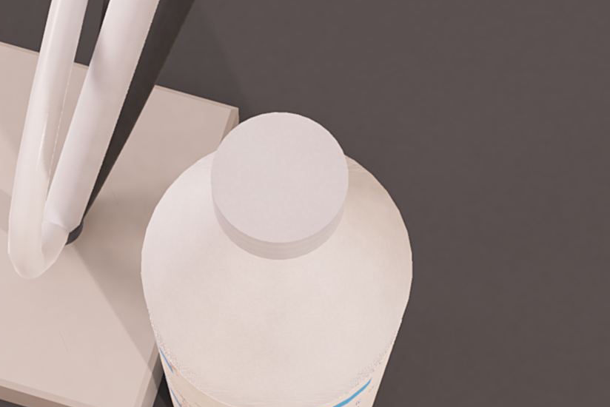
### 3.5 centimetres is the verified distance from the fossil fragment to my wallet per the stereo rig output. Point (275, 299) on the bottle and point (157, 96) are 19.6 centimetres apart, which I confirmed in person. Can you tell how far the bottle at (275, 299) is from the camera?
36.7 centimetres

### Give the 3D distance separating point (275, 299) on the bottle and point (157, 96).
19.6 centimetres

